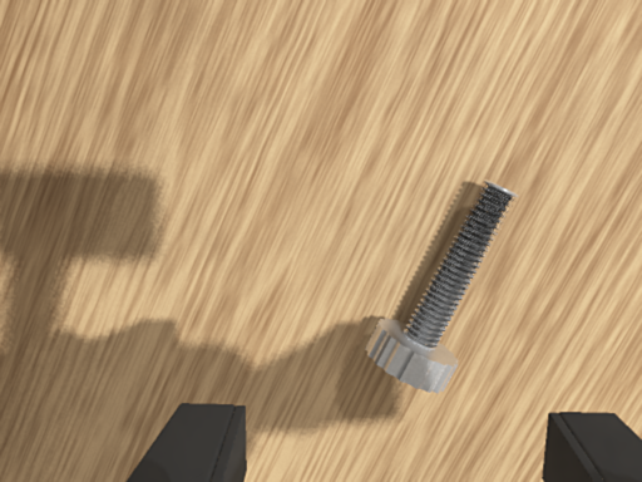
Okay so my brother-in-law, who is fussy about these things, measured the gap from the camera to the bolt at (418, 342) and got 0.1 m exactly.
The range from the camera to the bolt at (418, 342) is 0.1 m.
